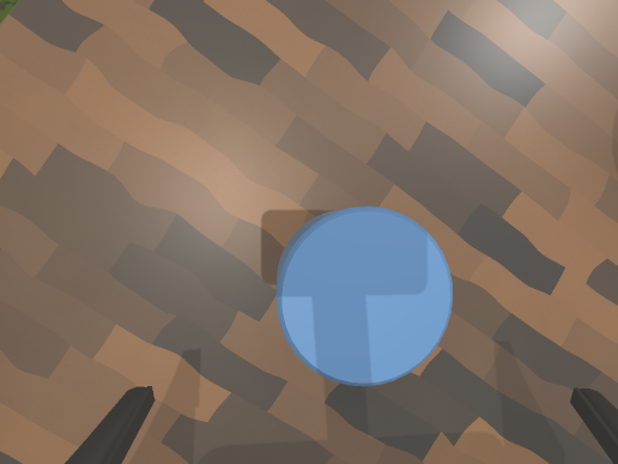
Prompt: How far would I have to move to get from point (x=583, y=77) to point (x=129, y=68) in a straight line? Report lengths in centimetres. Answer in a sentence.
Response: It comes to 17.2 centimeters.

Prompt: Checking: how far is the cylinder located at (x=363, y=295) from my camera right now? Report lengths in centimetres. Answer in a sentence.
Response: It's roughly 11.3 centimeters from the lens.

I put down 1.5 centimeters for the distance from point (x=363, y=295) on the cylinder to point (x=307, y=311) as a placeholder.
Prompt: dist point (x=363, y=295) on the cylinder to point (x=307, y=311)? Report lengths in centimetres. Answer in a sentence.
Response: My estimate is 1.6 centimeters.

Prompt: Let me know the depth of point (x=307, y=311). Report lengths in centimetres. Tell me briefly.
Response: 11.2 centimeters or so.

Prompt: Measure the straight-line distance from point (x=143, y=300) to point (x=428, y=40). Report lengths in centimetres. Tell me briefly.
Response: About 14.1 centimeters, straight-line.

